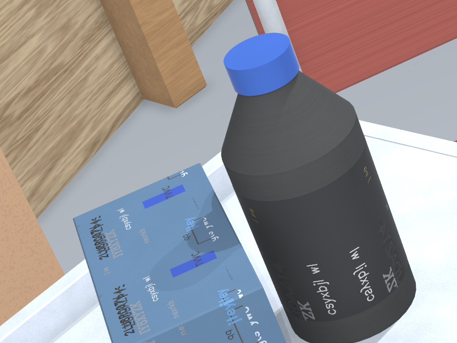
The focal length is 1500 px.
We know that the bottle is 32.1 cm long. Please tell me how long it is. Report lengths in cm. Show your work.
Physical size = 32.1 cm (as stated)
There's nothing to calculate: the length is 32.1 cm.
